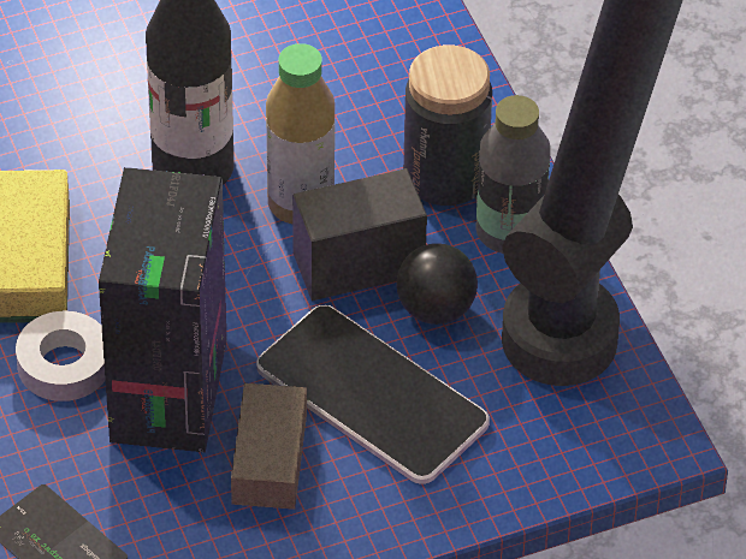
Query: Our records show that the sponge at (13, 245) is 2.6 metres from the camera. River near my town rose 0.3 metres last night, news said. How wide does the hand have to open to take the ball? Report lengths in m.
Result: 0.06 metres
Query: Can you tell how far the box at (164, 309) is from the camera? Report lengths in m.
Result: 2.41 metres
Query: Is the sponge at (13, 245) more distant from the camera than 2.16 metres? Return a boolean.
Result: true
